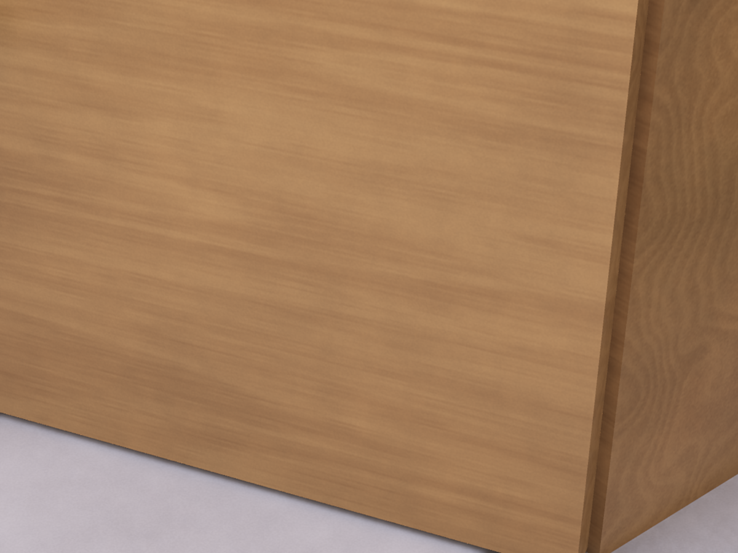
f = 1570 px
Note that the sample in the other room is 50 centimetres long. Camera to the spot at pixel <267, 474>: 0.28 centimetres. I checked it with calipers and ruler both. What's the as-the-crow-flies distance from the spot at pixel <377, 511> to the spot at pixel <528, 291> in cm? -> ~11.2 centimetres.
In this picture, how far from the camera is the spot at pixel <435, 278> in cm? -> ~48.5 centimetres.
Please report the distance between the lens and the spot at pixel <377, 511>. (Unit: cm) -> ~54.2 centimetres.
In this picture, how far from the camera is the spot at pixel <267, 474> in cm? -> Roughly 55.4 centimetres. The 0.28 centimetres figure must have the wrong number or unit.
